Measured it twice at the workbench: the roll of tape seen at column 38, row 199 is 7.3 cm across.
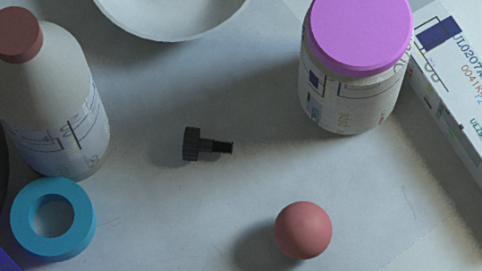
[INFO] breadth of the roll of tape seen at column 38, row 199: 7.3 cm
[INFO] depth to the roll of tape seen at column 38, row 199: 106.5 cm
